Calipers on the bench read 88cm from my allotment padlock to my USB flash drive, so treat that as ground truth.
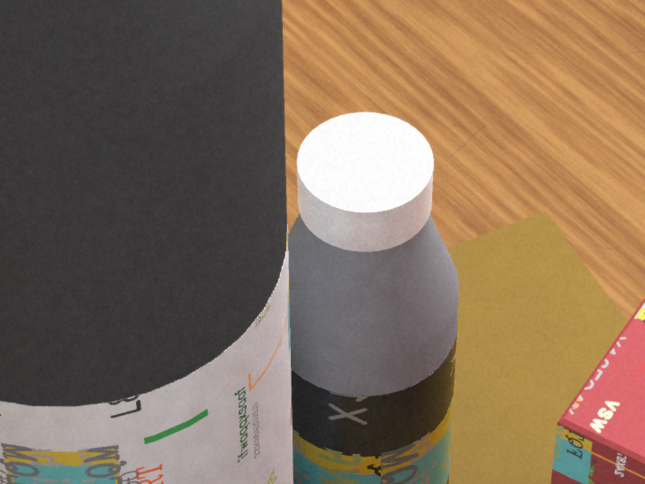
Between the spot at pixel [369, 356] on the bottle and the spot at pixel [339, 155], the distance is 5cm.
